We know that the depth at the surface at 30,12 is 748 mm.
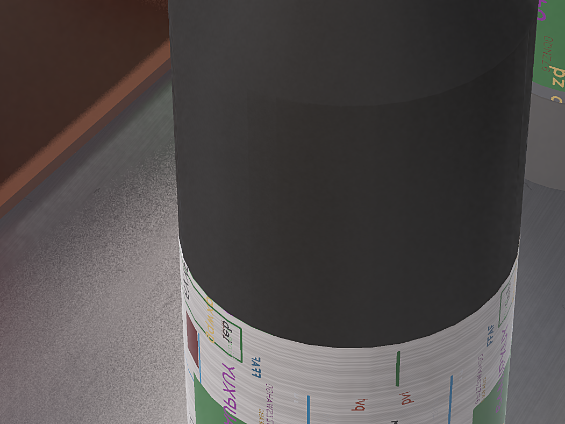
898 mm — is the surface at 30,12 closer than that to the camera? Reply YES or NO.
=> YES
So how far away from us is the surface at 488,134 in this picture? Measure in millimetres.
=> 450
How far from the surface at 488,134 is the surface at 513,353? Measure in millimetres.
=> 202
